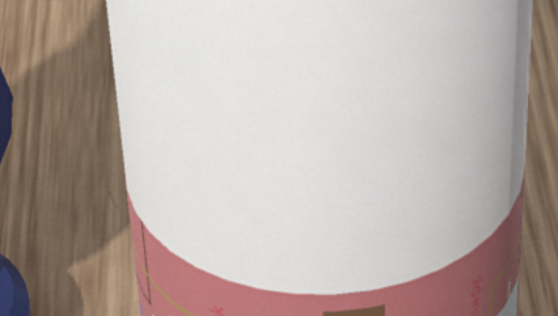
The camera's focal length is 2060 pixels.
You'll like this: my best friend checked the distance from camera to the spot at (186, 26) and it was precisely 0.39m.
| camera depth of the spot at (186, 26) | 0.39m |
